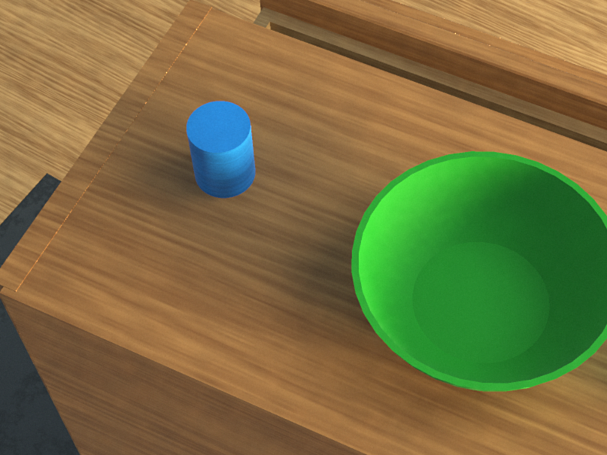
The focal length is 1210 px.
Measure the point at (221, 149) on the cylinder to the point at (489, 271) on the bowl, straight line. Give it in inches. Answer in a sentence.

Between the point at (221, 149) on the cylinder and the point at (489, 271) on the bowl, the distance is 5.2 in.

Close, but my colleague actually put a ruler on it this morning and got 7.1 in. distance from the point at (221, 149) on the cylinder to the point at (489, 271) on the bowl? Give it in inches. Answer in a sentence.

Measured point to point, the point at (221, 149) on the cylinder and the point at (489, 271) on the bowl are 7.1 in apart.

